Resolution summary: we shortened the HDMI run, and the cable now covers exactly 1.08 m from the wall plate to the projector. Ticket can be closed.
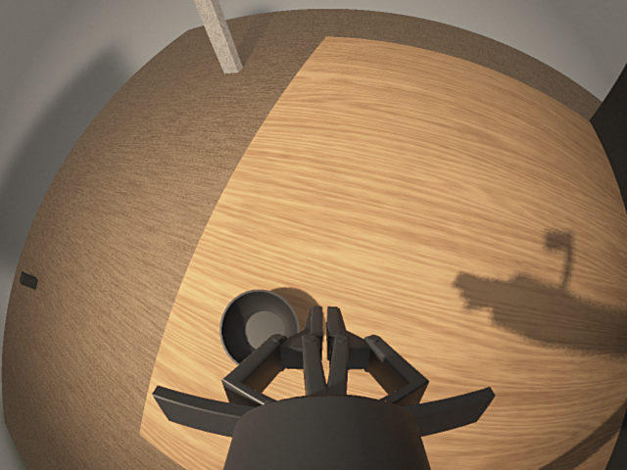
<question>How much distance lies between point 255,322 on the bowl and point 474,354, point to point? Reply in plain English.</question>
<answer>It's about 0.3 m.</answer>
